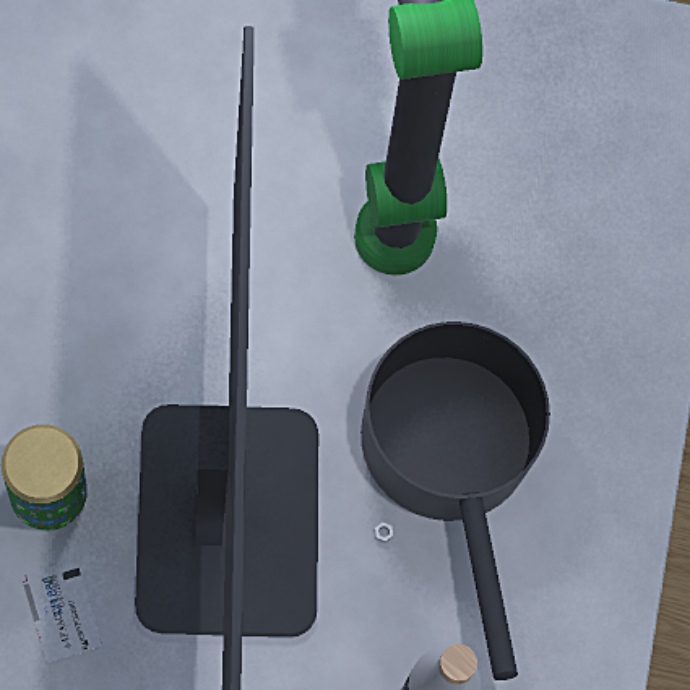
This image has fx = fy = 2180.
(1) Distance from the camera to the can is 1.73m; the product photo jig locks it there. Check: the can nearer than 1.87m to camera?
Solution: yep
